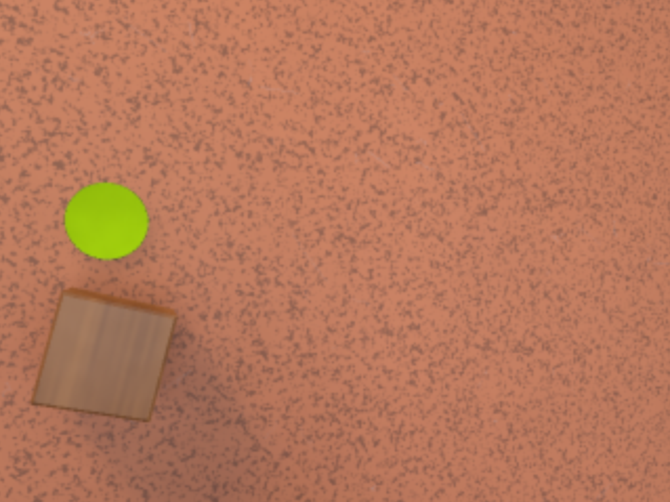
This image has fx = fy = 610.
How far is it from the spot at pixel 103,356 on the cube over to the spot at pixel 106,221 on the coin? Straight line: 5.1 centimetres.
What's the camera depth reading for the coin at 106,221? It's about 20.9 centimetres away.
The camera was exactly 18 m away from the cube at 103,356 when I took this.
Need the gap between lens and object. It looks closer to 18 centimetres, so I'd double-check that 18 m.
